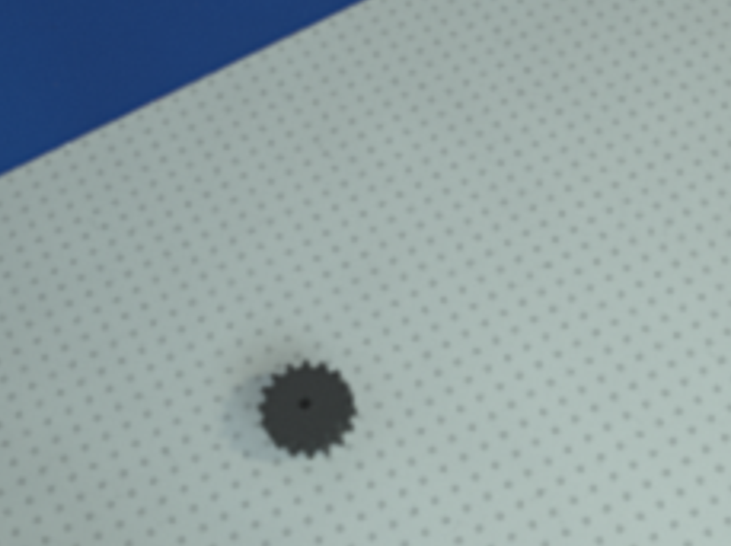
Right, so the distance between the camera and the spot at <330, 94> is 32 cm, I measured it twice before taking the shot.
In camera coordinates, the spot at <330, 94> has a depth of 32 cm.
